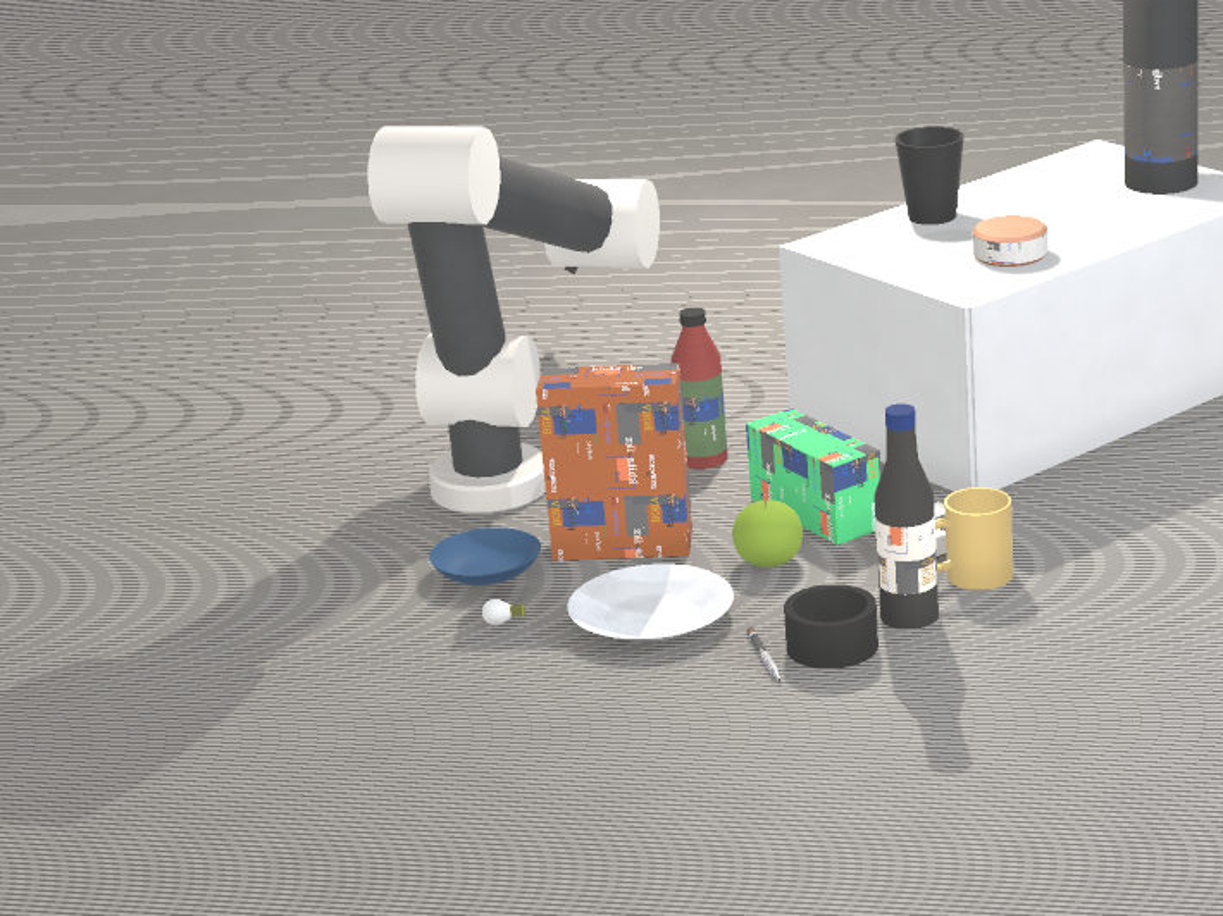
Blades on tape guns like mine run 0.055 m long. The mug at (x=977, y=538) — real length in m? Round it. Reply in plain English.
0.1 m end to end.
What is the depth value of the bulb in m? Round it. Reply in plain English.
The depth is 2.9 m.
